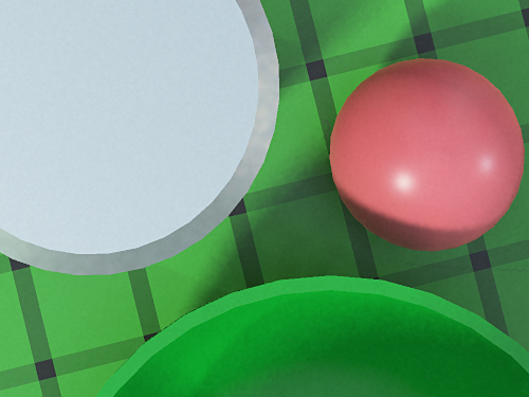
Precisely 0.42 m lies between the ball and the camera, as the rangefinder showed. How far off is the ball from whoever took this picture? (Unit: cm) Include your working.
Distance: about 42.0 cm (from the question)
So the depth is 42.0 cm.
